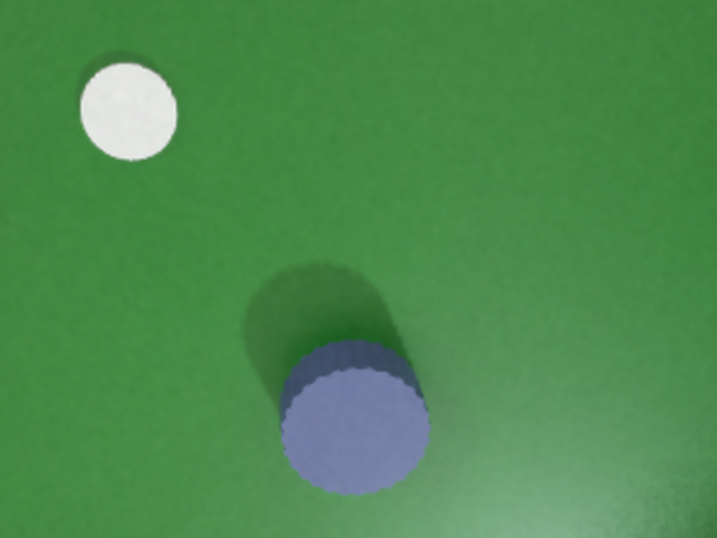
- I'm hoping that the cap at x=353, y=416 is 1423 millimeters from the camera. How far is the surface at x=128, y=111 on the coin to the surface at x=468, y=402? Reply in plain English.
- They're about 120 millimeters apart.
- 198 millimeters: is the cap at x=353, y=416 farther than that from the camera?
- yep
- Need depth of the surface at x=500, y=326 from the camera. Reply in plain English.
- Depth: 262 millimeters.
